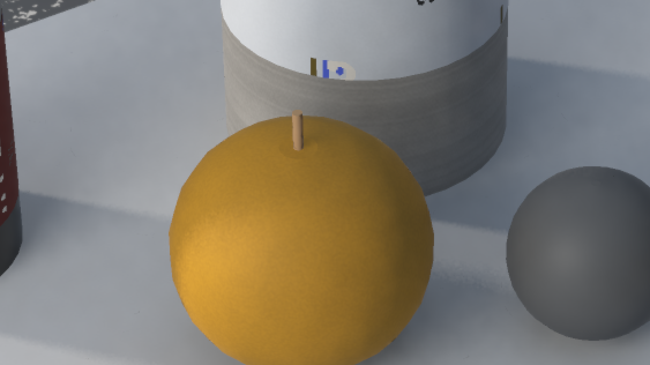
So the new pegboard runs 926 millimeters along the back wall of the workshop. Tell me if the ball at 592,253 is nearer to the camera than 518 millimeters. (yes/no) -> no
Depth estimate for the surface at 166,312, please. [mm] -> about 810 millimeters
